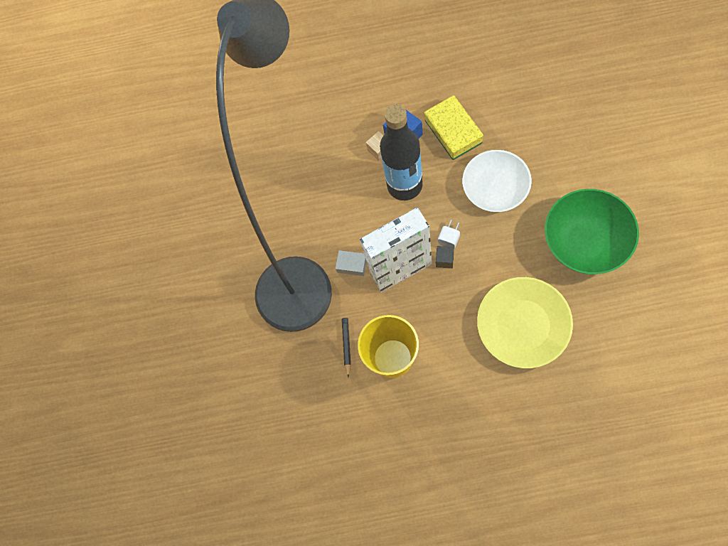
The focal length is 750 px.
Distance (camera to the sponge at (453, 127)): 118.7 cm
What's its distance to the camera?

It's 118.7 cm away.

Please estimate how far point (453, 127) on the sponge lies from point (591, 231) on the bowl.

26.7 cm

